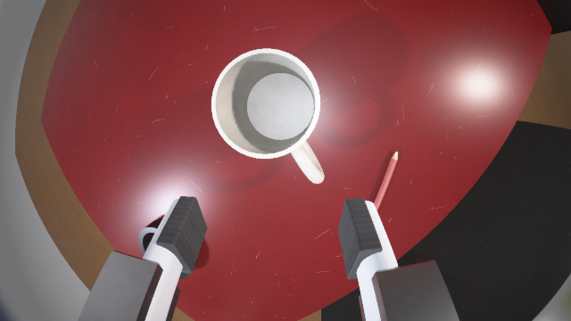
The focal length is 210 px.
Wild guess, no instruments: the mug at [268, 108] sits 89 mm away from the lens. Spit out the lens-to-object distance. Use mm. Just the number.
198
